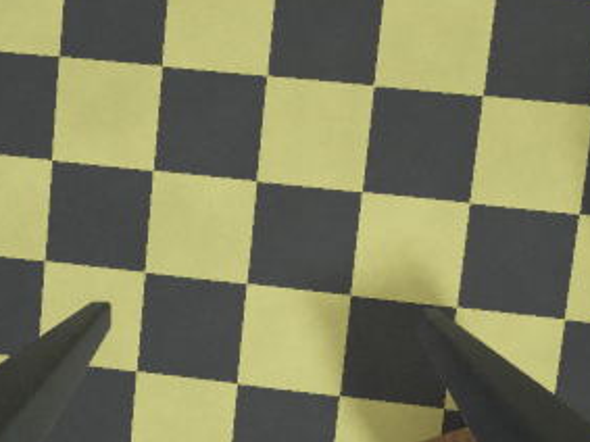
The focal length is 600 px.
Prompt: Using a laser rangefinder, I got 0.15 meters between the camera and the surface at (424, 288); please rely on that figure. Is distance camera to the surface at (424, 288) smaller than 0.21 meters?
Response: yes

